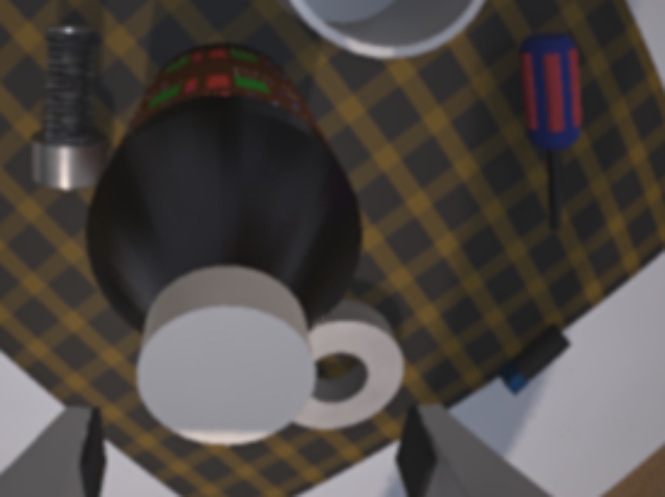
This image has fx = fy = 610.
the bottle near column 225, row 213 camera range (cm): 11.4
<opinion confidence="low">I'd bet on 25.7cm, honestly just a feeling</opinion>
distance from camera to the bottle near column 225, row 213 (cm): 11.4
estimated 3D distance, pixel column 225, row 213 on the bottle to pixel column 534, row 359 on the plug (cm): 24.9
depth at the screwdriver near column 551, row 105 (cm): 24.1
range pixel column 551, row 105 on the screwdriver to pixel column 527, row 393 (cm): 18.1
